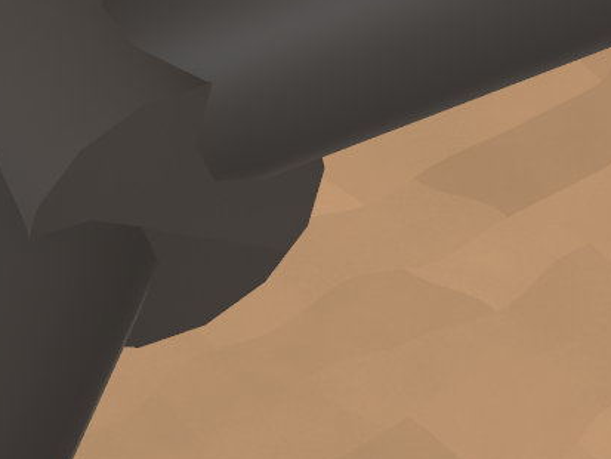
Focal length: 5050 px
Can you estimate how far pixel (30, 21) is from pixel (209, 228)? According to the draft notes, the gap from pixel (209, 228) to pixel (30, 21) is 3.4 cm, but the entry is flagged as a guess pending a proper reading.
Just about 4.3 cm.
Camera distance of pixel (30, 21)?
Somewhere near 78 cm.
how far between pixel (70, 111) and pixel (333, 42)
Roughly 4.2 cm.
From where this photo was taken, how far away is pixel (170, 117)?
Roughly 76.7 cm from the viewpoint.
